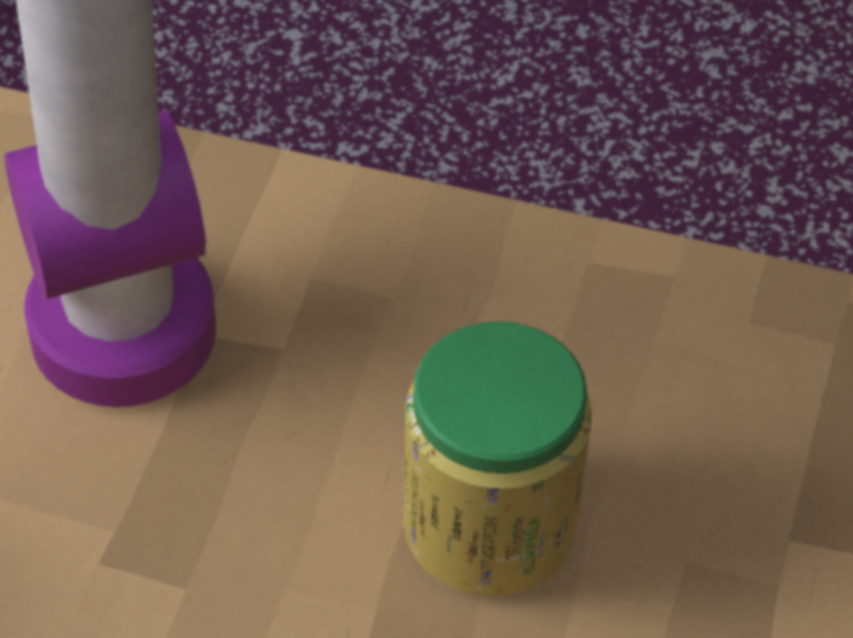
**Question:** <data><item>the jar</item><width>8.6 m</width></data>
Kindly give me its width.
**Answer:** It looks closer to 8.6 centimeters, so I'd double-check that 8.6 m.

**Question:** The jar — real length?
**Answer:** 14.3 centimeters.

